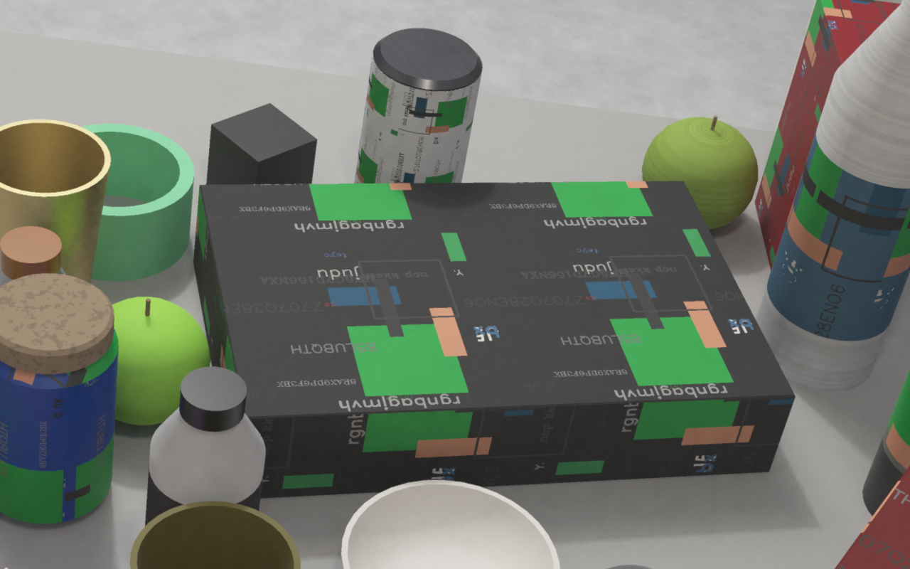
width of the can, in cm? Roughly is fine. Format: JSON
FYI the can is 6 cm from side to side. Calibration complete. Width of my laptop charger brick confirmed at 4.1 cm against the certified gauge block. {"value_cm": 6}
